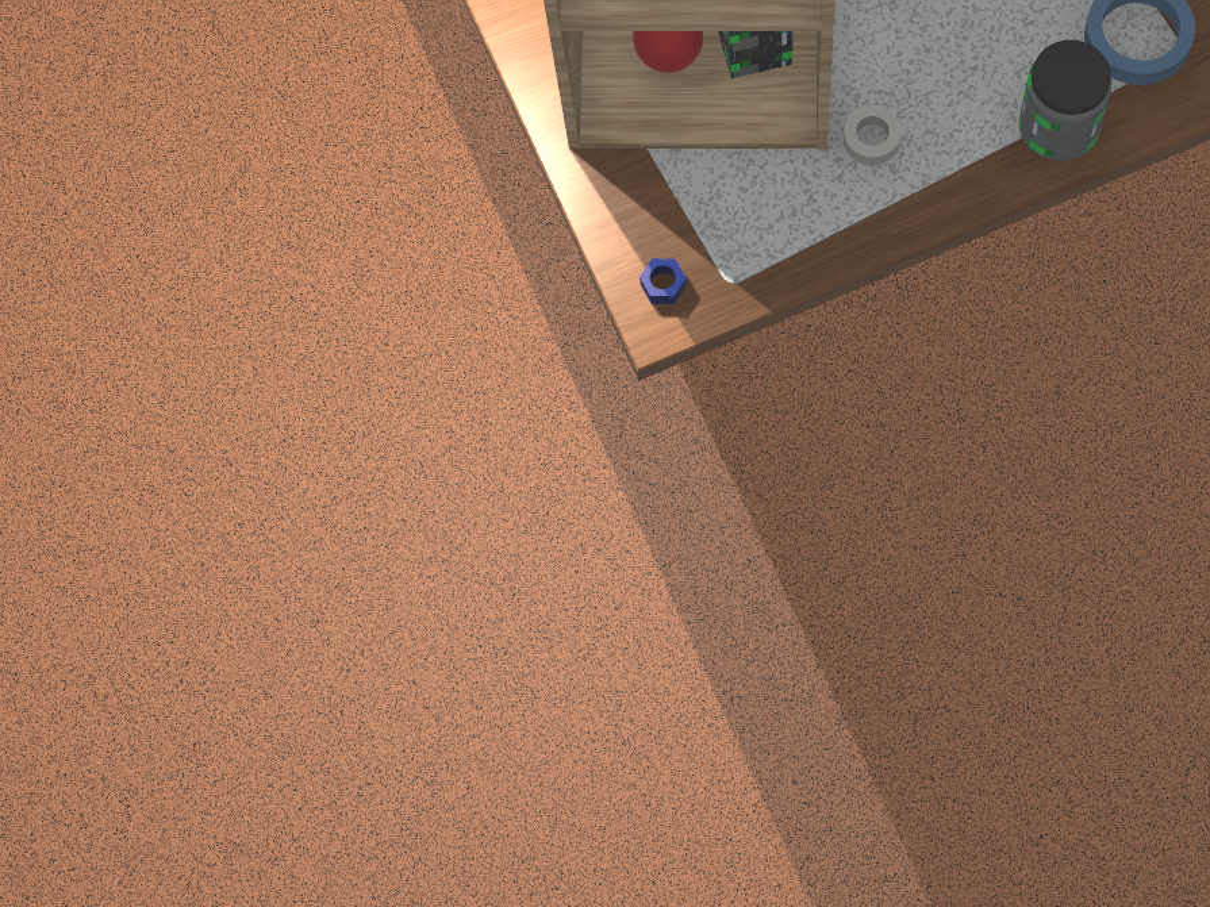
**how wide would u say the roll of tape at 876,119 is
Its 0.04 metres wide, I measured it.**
0.04 metres

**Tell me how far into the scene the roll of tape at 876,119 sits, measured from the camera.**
around 1.81 metres

